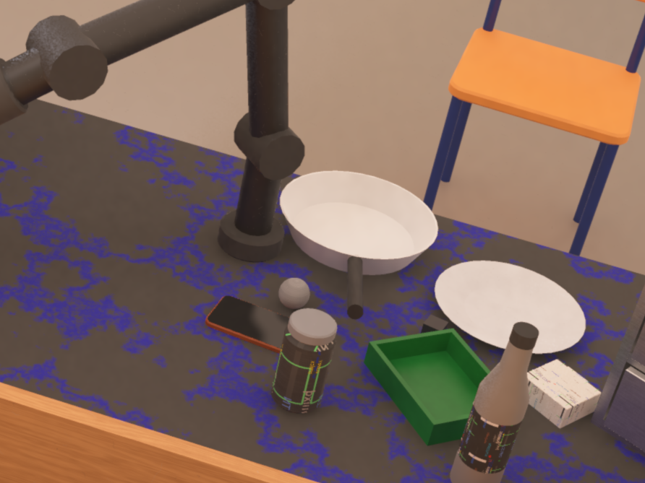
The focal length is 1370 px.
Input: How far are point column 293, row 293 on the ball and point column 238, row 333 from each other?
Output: ~0.3 feet
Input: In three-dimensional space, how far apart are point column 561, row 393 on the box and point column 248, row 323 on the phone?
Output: ~1.4 feet
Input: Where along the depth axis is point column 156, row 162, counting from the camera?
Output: ~7 feet
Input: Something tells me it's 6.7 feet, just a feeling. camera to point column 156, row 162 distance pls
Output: ~7 feet
